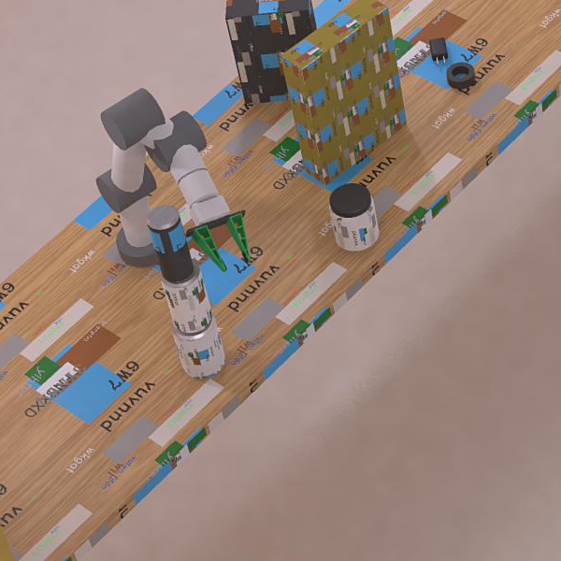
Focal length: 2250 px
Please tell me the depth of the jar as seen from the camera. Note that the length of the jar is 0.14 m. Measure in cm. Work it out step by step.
Real span = 14.0 cm (your figure)
Edges: (347, 184), (360, 249)
Apparent span = sqrt((360 - 347)^2 + (249 - 184)^2) = 66 px
Distance from the camera = focal length * real span / apparent span = 2250 * 14.0 / 66 = 477.3 cm
